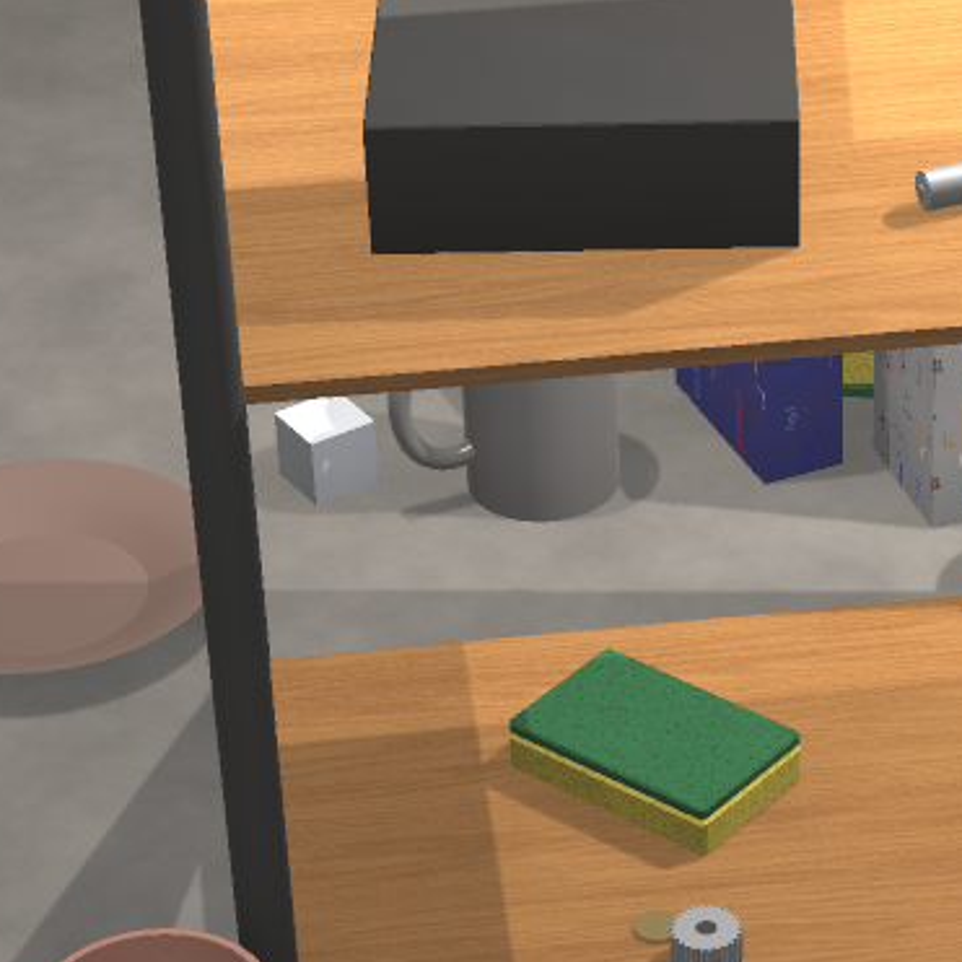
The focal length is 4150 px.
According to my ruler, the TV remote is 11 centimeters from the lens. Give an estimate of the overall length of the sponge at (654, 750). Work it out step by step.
Depth ≈ 167.4 cm
Edge pixels: (543, 697), (769, 802)
Size in pixels = √((769 - 543)² + (802 - 697)²) = 249 px
Real size = depth · size in pixels / focal length = 167.4 · 249 / 4150 = 10.0 cm
